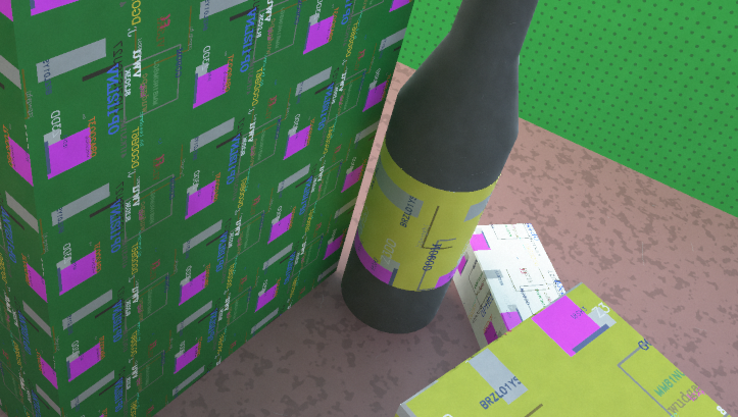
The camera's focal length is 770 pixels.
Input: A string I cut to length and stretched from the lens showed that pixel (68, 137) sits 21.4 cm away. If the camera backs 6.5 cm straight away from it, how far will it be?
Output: That comes to 27.9 cm.
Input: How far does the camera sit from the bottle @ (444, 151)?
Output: It's 34.4 cm away.
